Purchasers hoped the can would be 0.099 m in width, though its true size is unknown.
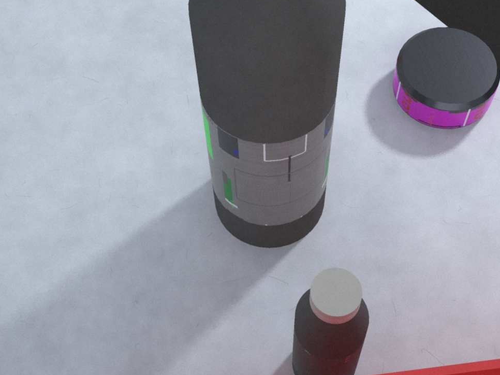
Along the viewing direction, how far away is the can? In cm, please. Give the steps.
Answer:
Actual size ≈ 8.3 cm
Edges: (396, 63), (495, 92)
Apparent size = √((495 − 396)² + (92 − 63)²) = 103 px
Focal length ≈ 840 px
Depth = focal length × actual size ÷ apparent size = 840 × 8.3 ÷ 103 = 67.7 cm
